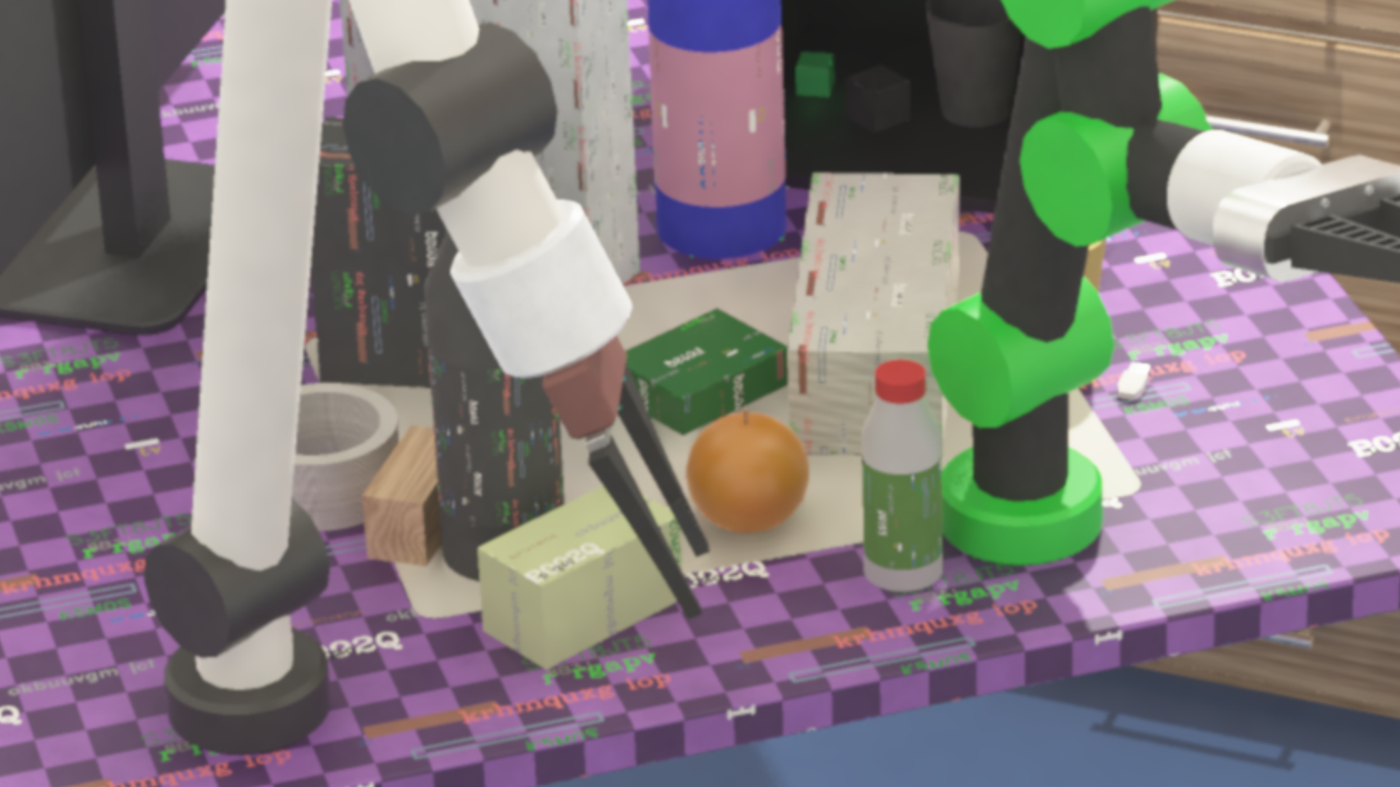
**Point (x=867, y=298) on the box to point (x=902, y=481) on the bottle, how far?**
~0.22m.

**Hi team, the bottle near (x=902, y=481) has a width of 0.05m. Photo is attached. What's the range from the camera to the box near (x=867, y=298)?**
~3.42m.

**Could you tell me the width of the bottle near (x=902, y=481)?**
0.05m.

